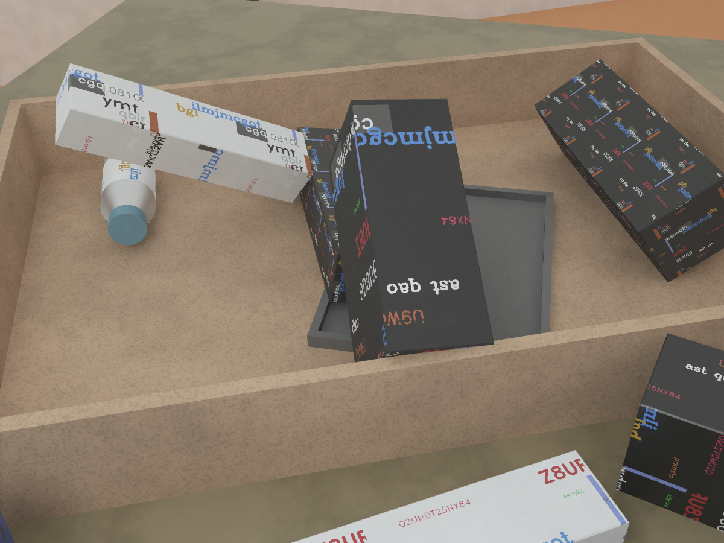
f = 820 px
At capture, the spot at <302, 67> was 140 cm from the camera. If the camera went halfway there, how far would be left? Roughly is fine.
70 cm
